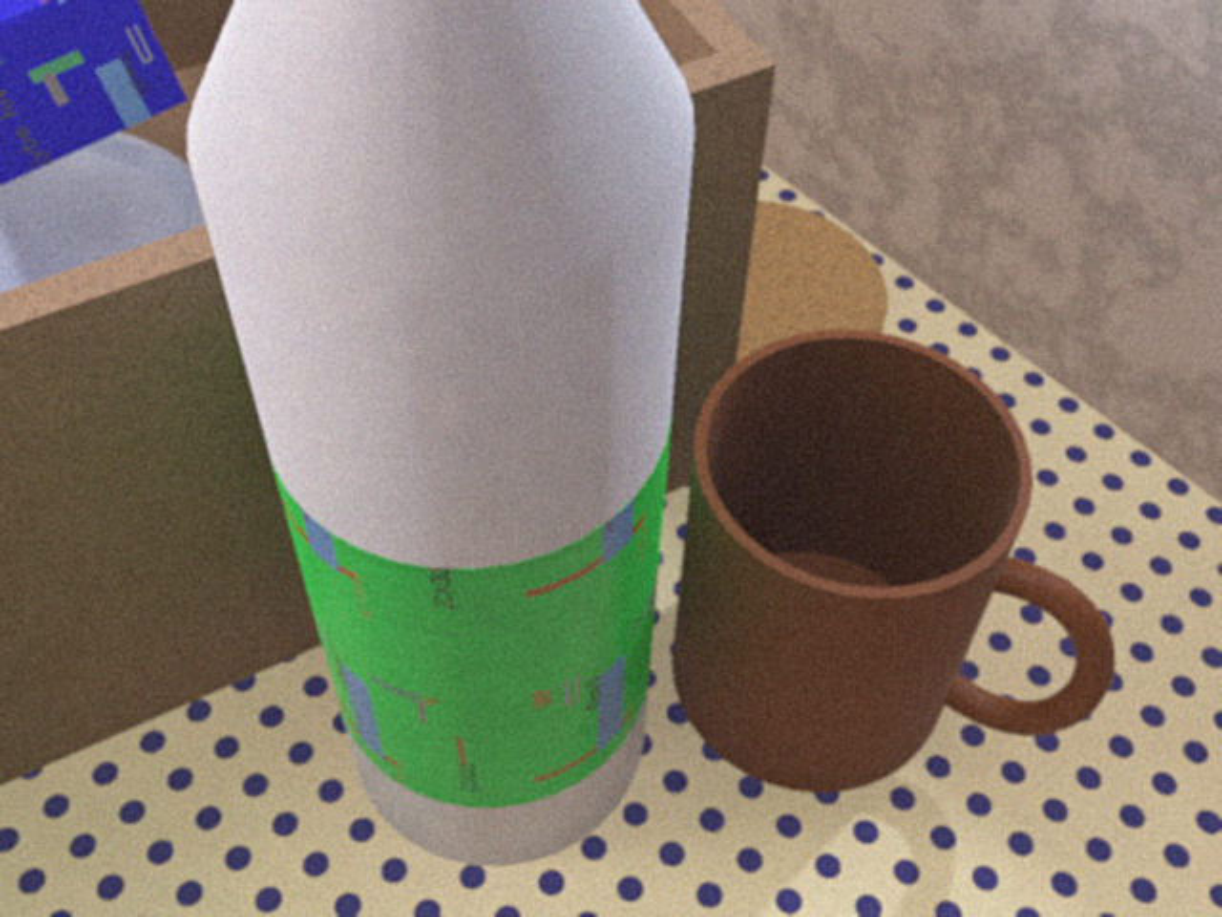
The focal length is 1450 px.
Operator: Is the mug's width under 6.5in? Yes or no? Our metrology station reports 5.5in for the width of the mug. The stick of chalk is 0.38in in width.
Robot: Yes.
